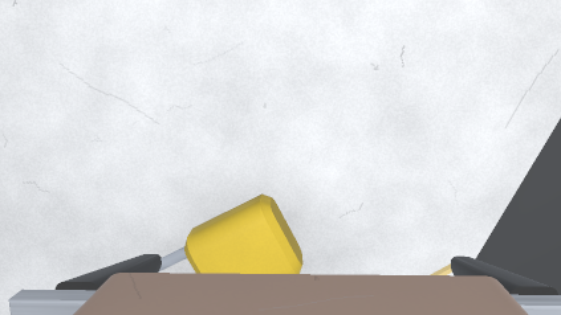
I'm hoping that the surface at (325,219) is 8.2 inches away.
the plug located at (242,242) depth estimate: 6.4 inches
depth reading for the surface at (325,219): 7.1 inches
